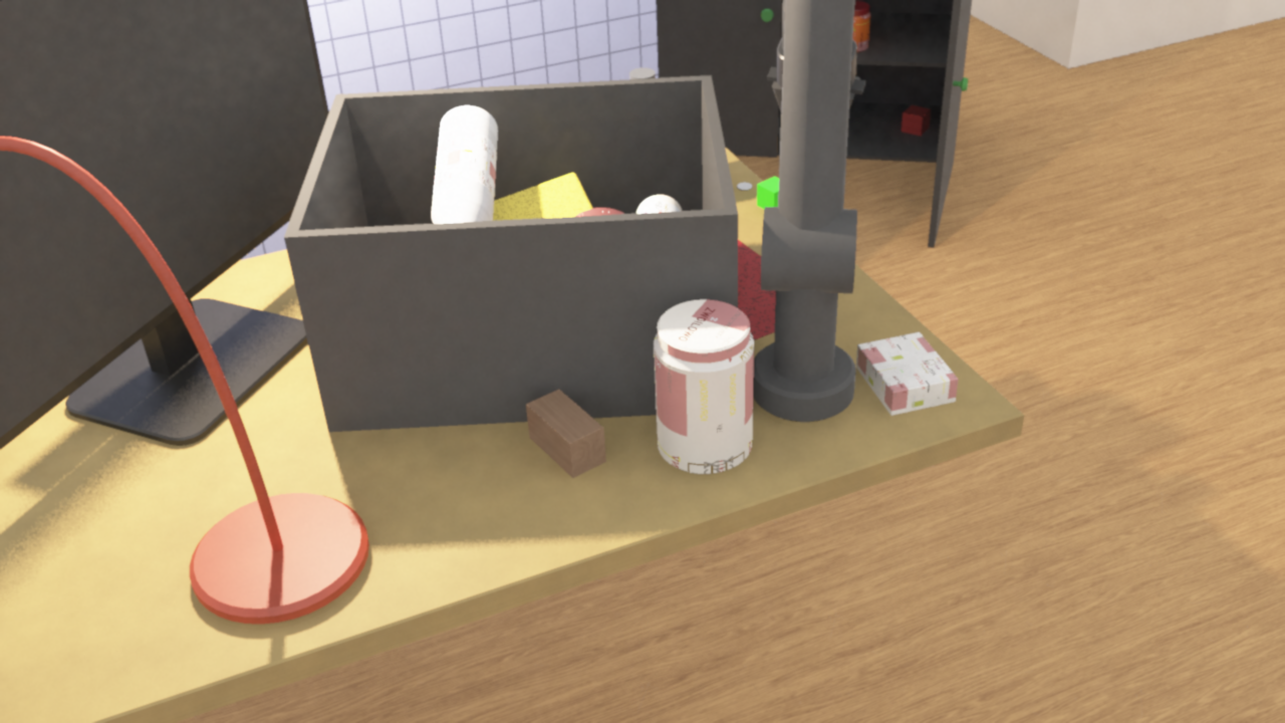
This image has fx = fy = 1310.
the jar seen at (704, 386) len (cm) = 15.8
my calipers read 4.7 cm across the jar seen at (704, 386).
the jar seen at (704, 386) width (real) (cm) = 4.7
